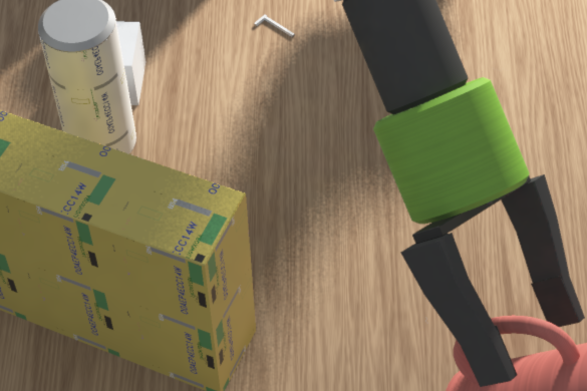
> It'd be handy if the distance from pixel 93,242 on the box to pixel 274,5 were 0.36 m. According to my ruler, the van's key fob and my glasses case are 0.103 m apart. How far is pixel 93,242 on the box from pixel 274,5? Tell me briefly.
Somewhere around 0.371 m.
